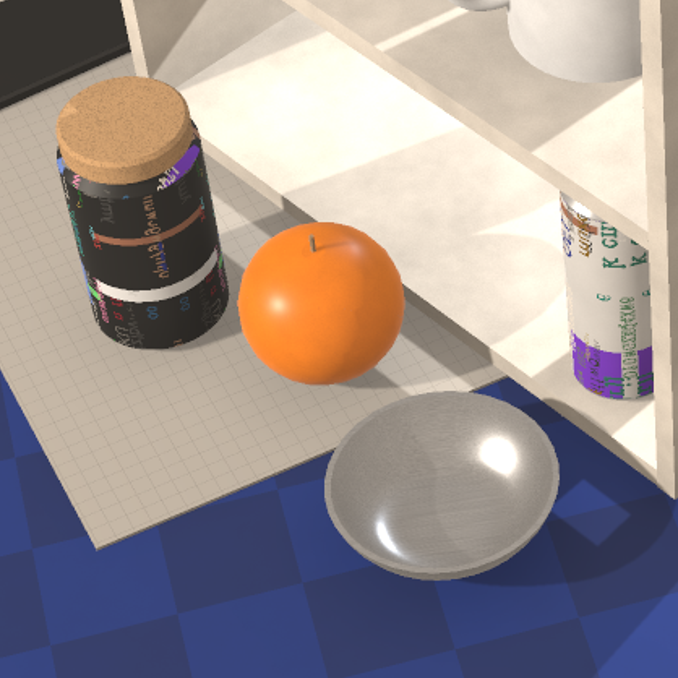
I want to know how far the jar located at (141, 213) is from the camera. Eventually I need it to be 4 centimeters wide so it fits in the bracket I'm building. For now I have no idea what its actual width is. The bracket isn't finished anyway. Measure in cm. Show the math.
Real size ~ 6.7 cm
Opposite edges: (74, 228), (210, 197)
Size in pixels = sqrt((210 - 74)**2 + (228 - 197)**2) = 139 px
Focal length ~ 2900 px
Distance from the camera = focal length * real size / size in pixels = 2900 * 6.7 / 139 = 139.8 cm
